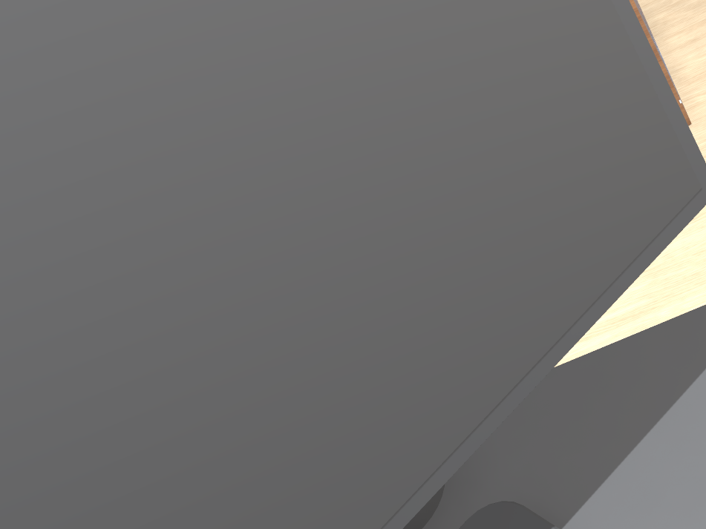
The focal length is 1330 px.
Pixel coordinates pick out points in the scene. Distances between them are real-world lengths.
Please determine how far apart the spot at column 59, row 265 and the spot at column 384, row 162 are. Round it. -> 15 cm
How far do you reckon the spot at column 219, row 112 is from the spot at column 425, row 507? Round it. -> 36 cm
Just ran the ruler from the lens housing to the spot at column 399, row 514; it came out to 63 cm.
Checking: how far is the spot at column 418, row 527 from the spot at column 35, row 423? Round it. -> 35 cm
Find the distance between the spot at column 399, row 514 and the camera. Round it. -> 63 cm
